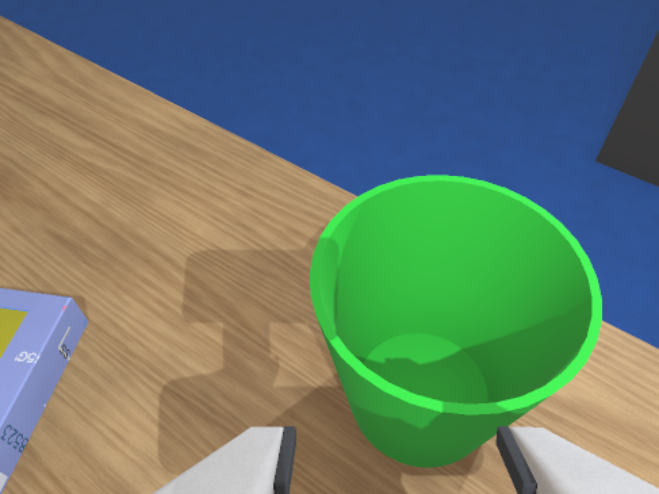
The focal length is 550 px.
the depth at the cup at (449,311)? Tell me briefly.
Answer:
Estimated at 24.6 cm.
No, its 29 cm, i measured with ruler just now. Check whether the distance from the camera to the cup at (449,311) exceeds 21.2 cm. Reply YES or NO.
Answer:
YES
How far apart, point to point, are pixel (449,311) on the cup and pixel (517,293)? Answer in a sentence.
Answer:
It comes to 4.8 cm.
